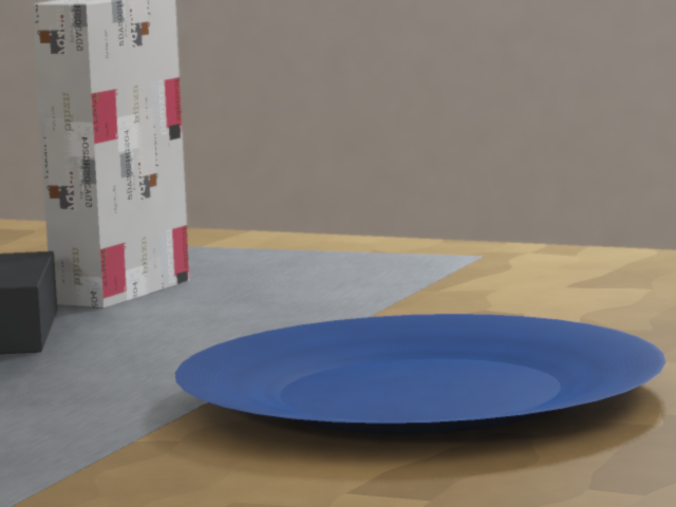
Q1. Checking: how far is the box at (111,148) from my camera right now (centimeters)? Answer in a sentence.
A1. That's 139.2 cm.

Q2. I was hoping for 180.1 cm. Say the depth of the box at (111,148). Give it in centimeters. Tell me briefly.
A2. Approximately 139.2 cm.

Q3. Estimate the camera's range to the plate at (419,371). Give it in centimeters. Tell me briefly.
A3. Around 117.9 cm.

